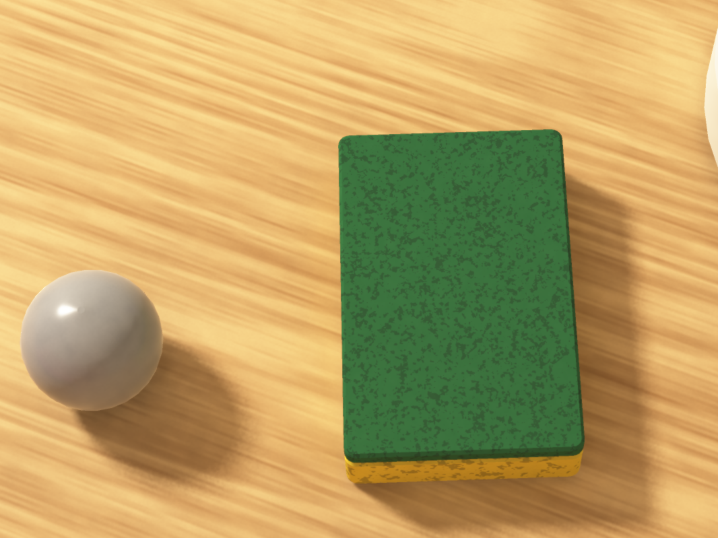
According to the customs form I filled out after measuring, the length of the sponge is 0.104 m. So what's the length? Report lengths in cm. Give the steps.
Real size = 10.4 cm (as stated)
No estimate is needed, so the answer is 10.4 cm.
